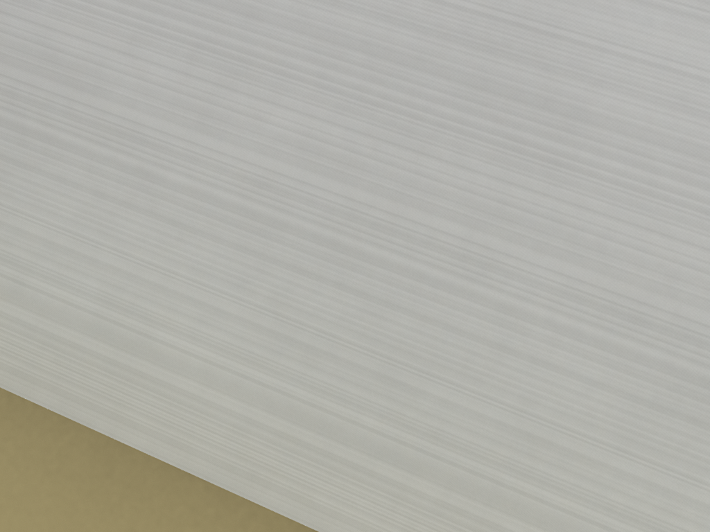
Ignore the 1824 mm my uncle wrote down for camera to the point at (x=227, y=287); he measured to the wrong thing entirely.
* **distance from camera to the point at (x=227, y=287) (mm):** 465
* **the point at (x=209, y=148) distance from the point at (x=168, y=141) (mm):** 16
